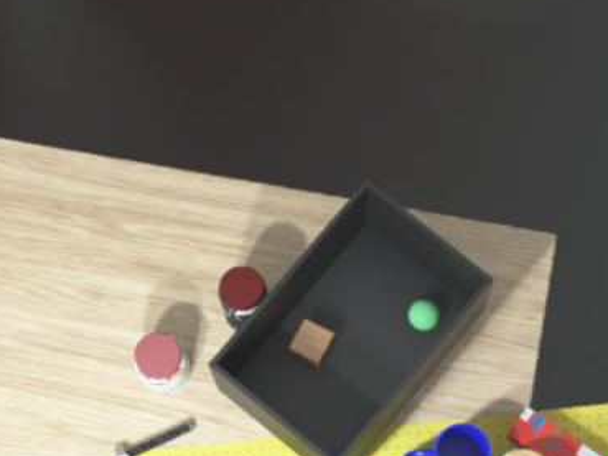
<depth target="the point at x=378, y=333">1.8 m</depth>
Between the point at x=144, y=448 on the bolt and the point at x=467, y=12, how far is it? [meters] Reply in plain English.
The Euclidean distance from the point at x=144, y=448 on the bolt to the point at x=467, y=12 measures 1.03 m.
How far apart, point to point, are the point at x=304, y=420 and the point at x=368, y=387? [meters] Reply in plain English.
Taking depth into account, the point at x=304, y=420 and the point at x=368, y=387 are 0.07 m apart.
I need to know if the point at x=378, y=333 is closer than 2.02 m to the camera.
yes
